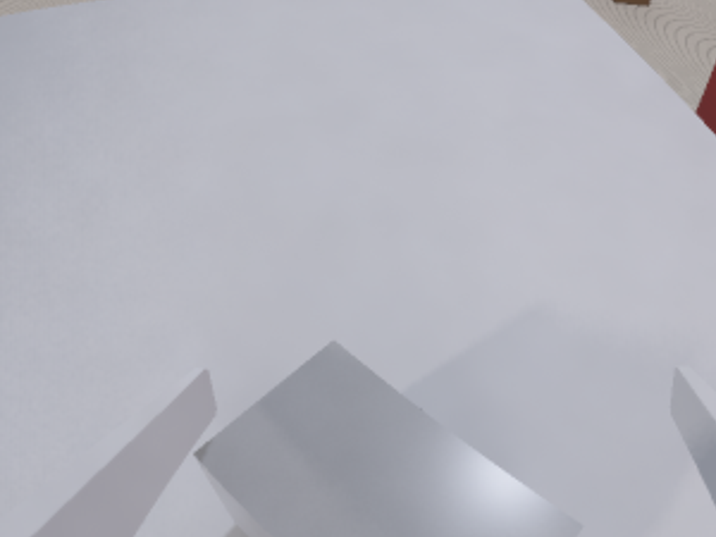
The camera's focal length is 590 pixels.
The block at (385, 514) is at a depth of 13.3 centimeters.
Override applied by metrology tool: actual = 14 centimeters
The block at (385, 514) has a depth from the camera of 14 centimeters.
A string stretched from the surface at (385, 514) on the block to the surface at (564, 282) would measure 16.8 centimeters.
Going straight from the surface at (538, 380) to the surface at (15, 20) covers 55.2 centimeters.
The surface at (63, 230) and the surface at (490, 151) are 24.6 centimeters apart.
